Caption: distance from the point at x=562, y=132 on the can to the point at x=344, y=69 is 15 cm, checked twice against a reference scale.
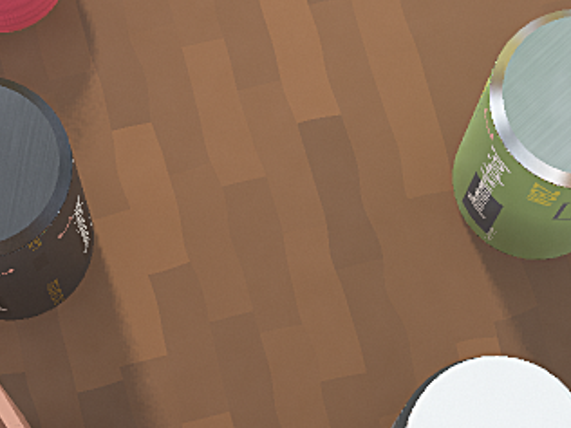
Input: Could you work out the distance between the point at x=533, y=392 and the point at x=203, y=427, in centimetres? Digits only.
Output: 14.9
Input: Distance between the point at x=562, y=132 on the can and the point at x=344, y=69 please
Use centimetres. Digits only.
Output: 15
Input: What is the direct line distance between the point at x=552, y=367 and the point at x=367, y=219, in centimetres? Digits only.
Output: 9.3
